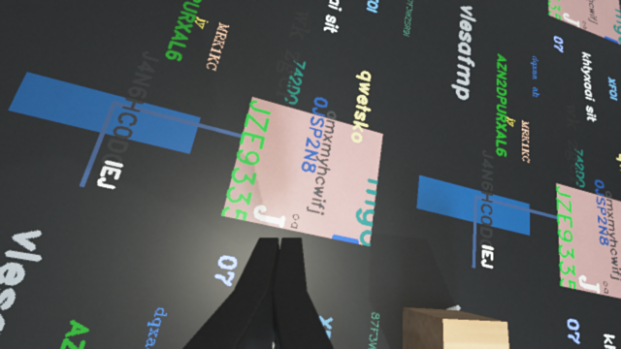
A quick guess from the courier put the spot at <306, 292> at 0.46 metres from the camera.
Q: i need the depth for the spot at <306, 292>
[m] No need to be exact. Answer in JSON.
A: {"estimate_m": 0.08}
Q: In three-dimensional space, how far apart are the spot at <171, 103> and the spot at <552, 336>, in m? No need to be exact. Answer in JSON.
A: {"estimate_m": 0.21}
